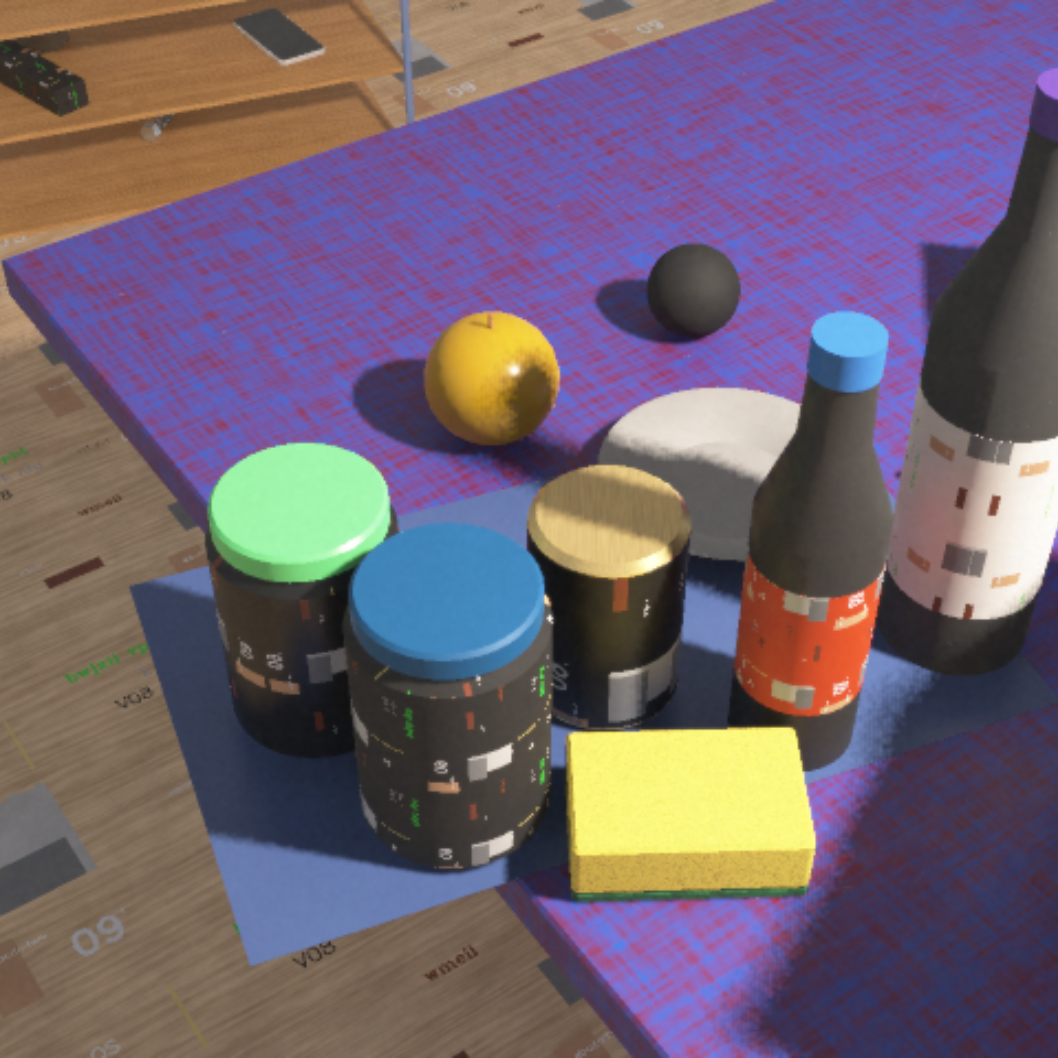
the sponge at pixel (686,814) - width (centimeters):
7.4
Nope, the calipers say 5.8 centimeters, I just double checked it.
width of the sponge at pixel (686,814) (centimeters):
5.8
